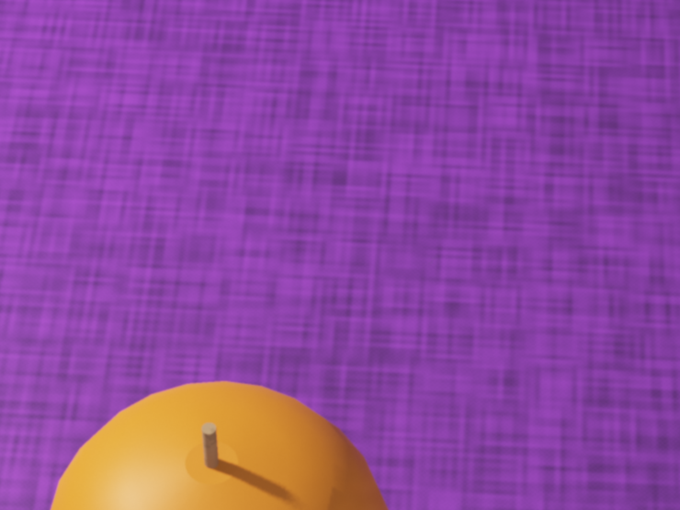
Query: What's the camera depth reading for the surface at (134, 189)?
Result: 57.1 cm
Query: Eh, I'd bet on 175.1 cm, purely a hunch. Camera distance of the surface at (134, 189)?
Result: 57.1 cm
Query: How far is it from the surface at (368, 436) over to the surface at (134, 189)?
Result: 8.5 cm
